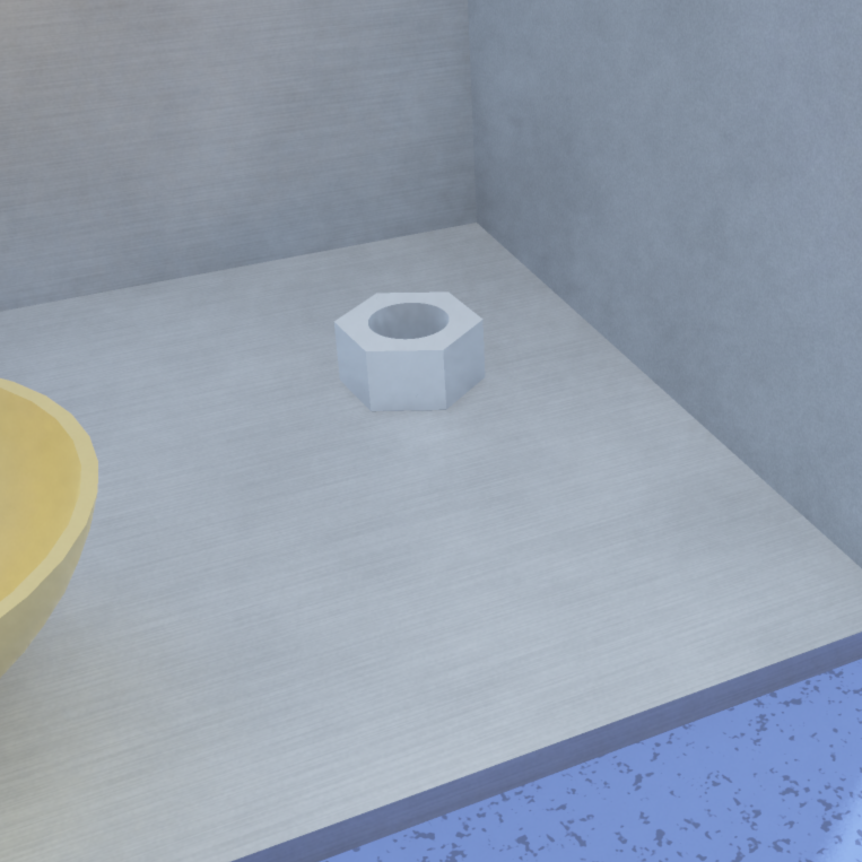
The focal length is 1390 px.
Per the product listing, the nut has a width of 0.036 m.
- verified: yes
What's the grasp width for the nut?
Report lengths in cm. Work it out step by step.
True size = 3.6 cm (as stated)
Answer: 3.6 cm
